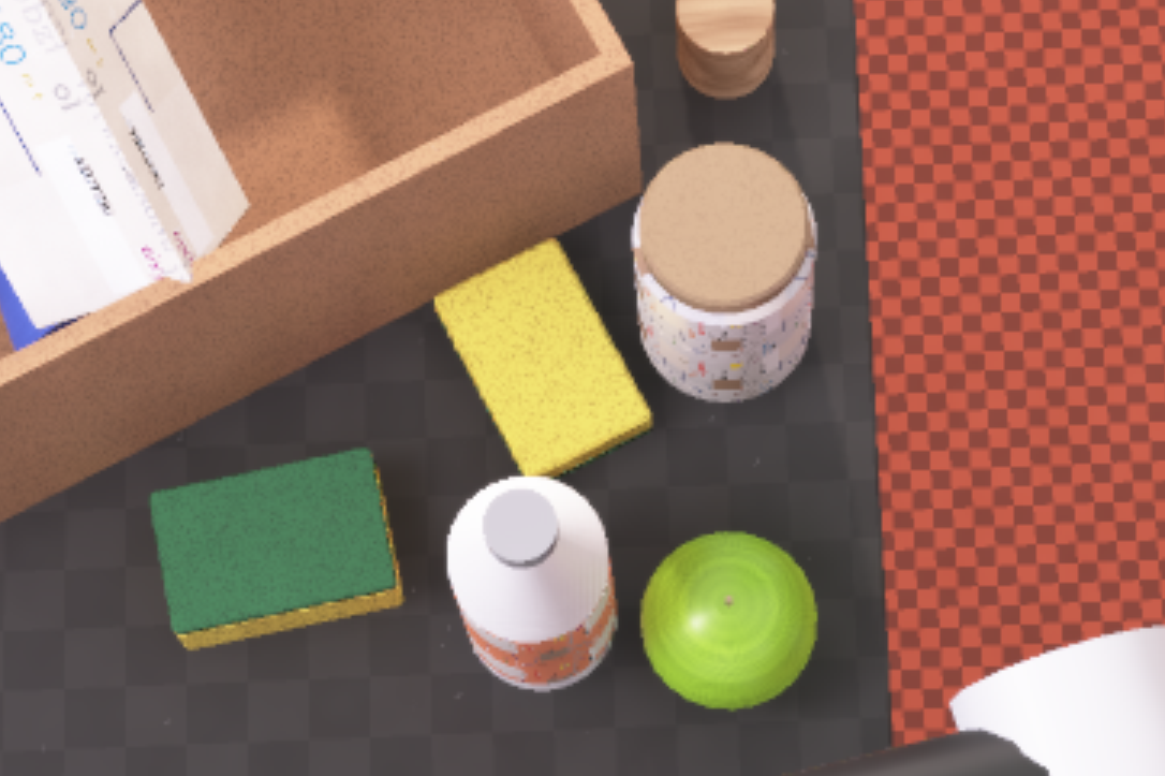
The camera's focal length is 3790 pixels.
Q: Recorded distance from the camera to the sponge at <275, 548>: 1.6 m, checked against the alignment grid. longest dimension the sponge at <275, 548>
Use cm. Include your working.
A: Depth = 160.0 cm (from the question)
Edge pixels: (161, 573), (387, 525)
Span in pixels = sqrt((387 - 161)^2 + (573 - 525)^2) = 231 px
Real span = depth * span in pixels / focal length = 160.0 * 231 / 3790 = 9.8 cm
